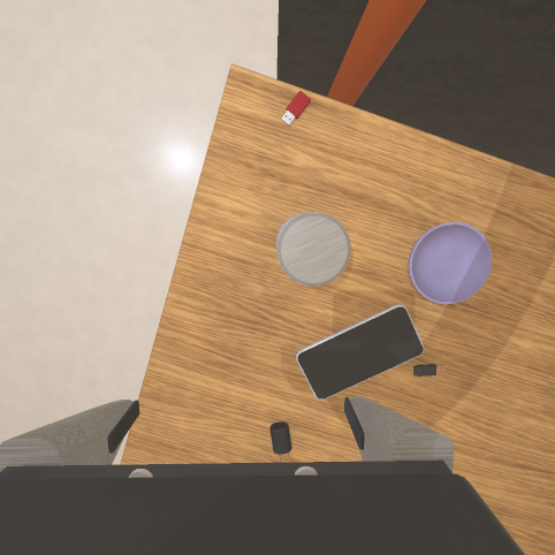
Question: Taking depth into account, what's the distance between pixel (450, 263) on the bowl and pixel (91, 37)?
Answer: 1261 millimetres

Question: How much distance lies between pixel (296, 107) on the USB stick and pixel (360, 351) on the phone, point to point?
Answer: 312 millimetres

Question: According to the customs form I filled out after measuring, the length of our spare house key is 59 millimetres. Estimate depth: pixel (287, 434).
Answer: 508 millimetres

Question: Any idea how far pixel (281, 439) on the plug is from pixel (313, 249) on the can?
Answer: 276 millimetres

